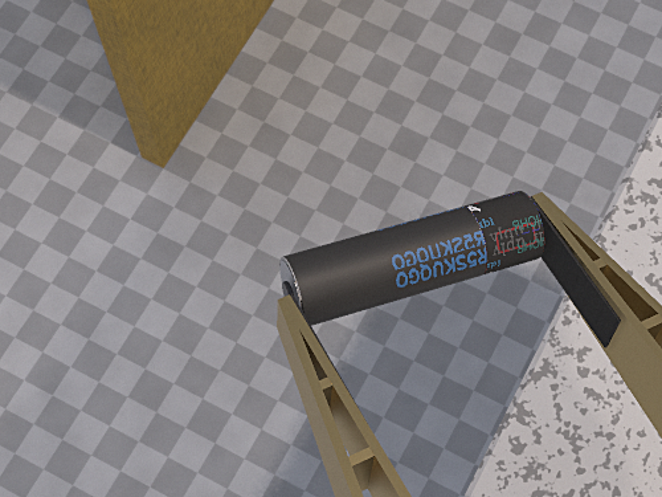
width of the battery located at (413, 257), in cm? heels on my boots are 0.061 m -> 1.8
